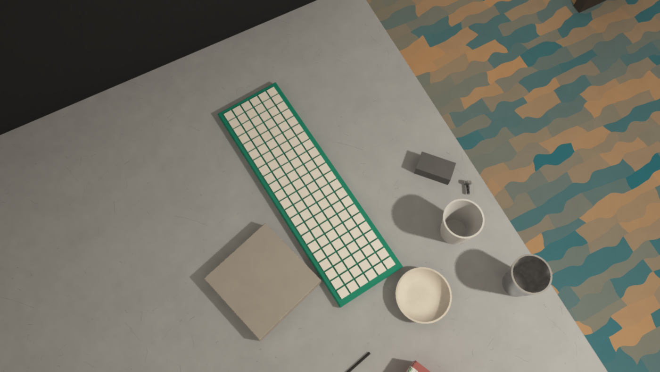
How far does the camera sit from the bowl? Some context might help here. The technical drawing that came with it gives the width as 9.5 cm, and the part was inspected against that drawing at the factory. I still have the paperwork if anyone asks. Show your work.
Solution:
True span = 9.5 cm (from the question)
Edge pixels: (395, 295), (451, 295)
Span in pixels = 451 - 395 = 56 px
Focal length ≈ 560 px
Distance from the camera = focal length × true span / span in pixels = 560 × 9.5 / 56 = 95.0 cm
